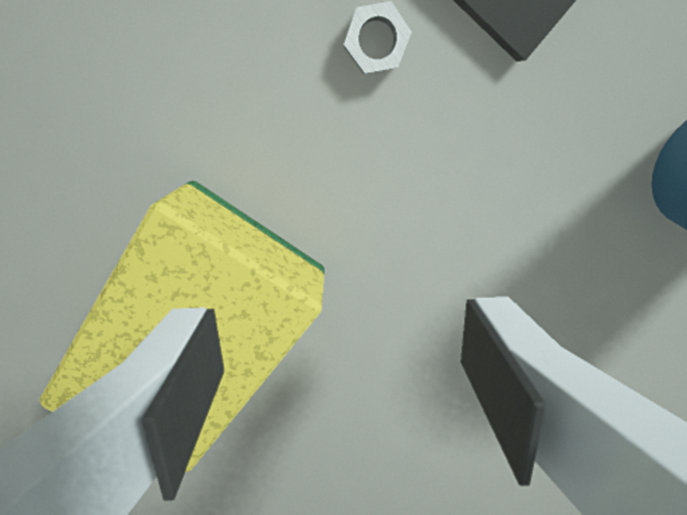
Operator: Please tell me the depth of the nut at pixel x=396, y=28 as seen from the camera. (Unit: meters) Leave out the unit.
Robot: 0.132
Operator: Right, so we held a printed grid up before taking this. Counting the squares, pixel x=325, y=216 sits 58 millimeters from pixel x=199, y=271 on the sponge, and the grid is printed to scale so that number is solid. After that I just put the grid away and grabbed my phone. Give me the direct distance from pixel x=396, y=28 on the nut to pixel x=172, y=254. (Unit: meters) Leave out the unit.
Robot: 0.108
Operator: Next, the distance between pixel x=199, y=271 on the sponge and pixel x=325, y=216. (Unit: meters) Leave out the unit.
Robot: 0.058
